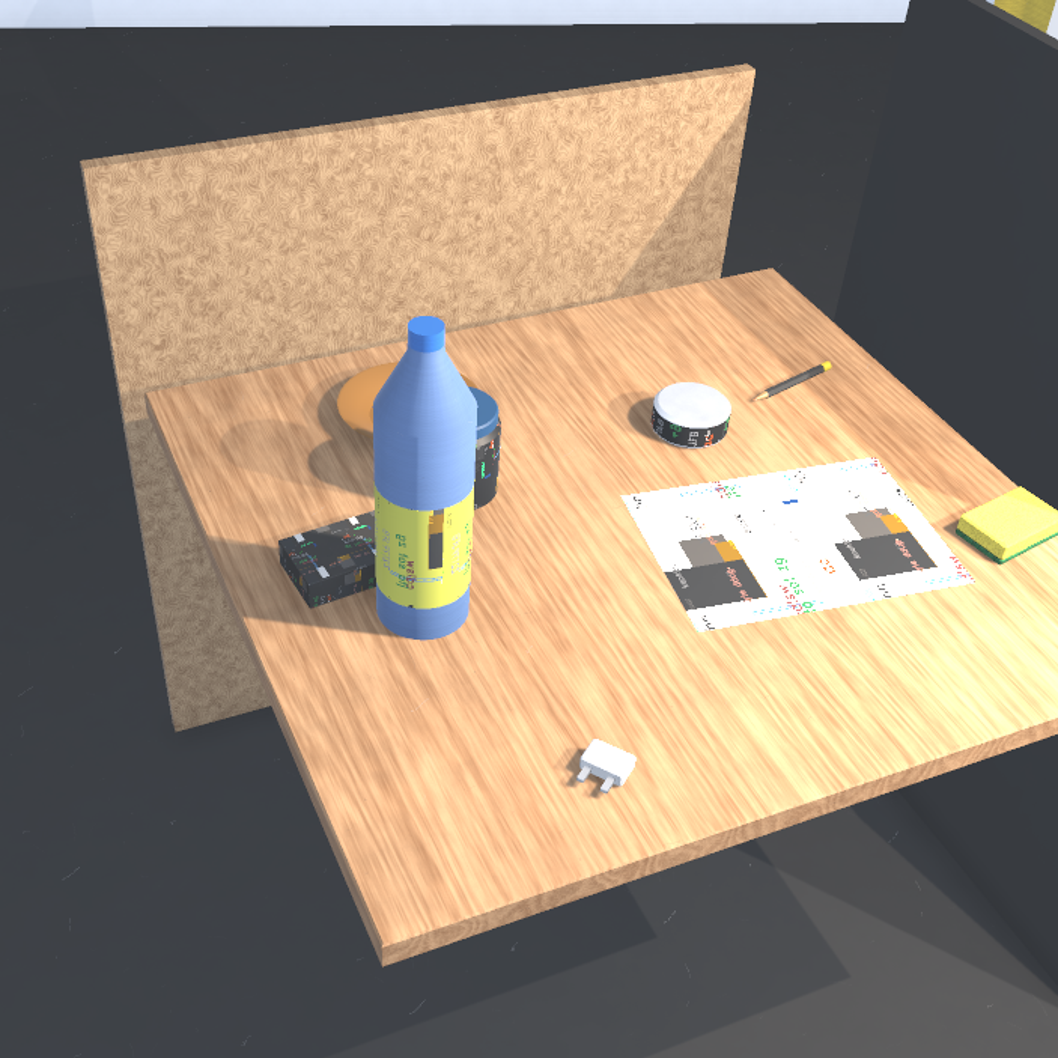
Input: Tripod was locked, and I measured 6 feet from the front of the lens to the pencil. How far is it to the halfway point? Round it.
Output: 3 feet
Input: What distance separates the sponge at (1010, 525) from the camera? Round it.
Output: 5 feet
